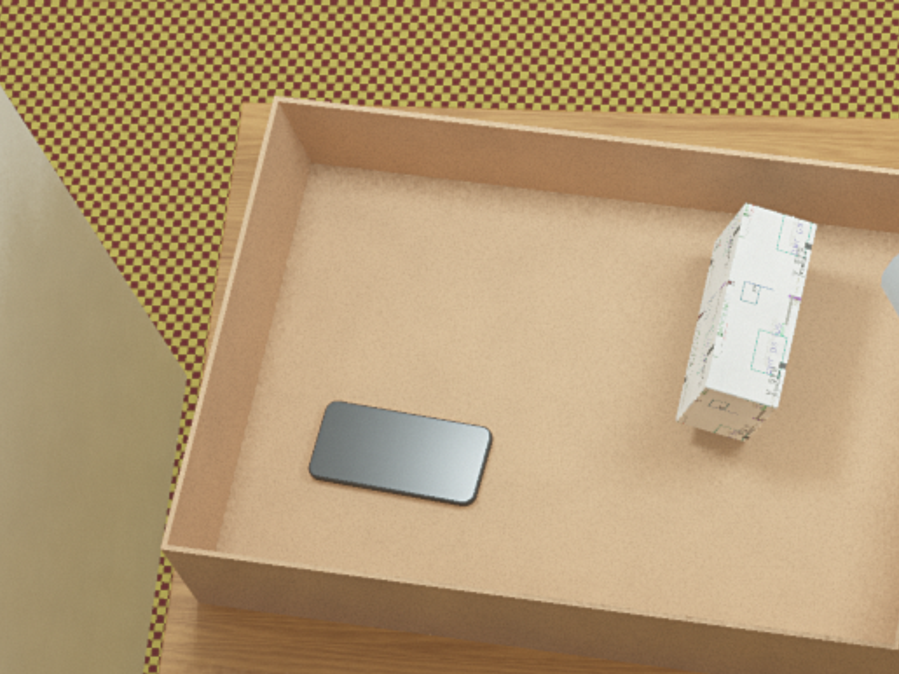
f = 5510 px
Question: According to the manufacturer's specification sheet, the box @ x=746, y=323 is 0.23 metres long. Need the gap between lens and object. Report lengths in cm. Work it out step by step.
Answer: True size = 23.0 cm (as stated)
Endpoints: (722, 434), (770, 212)
Size in pixels = √((770 − 722)² + (434 − 212)²) = 227 px
Depth = focal length × true size / size in pixels = 5510 × 23.0 / 227 = 558.3 cm
